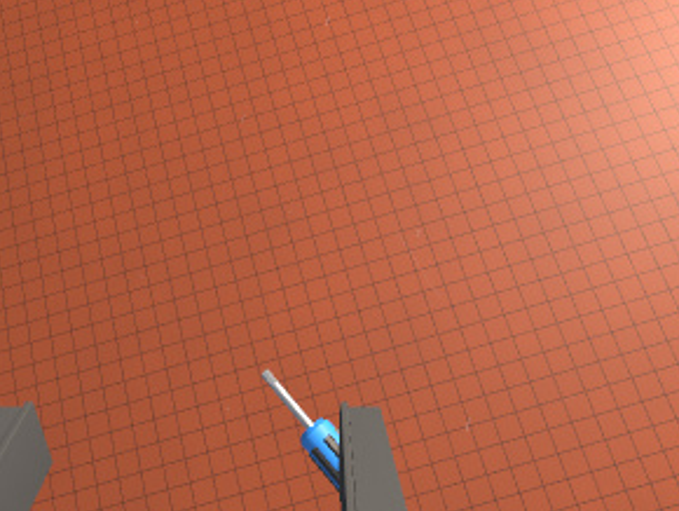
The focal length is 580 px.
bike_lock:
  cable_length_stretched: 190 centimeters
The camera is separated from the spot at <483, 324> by 34.4 centimeters.
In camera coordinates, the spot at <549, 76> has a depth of 38.8 centimeters.
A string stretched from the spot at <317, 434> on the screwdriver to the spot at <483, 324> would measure 11.6 centimeters.
